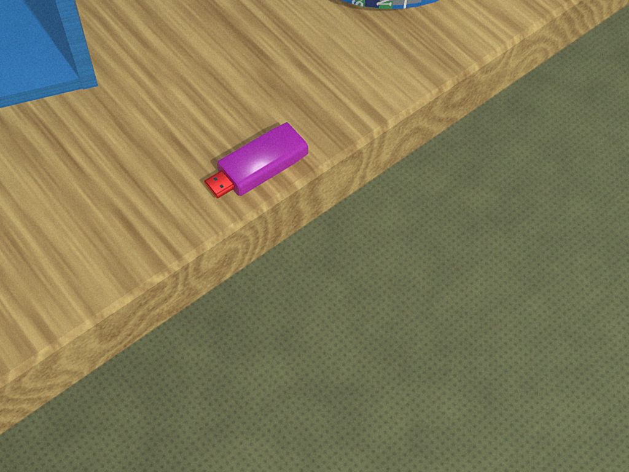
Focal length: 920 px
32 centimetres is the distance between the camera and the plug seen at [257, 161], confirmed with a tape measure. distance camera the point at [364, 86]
34.8 centimetres from the camera.
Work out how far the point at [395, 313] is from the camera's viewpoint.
123.5 centimetres.
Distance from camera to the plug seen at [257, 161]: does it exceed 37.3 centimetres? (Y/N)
N
